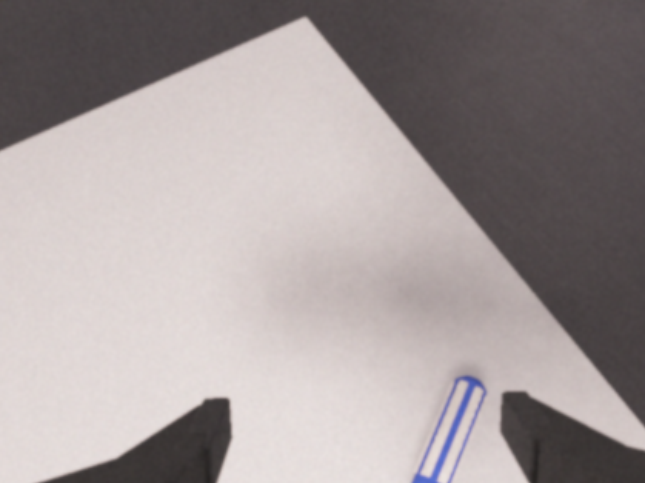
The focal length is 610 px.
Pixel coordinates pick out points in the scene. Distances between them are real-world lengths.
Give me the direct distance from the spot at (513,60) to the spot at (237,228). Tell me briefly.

20.9 centimeters

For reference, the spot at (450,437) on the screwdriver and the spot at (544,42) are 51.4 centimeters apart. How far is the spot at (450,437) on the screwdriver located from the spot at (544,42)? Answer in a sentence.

I get 51.4 centimeters.

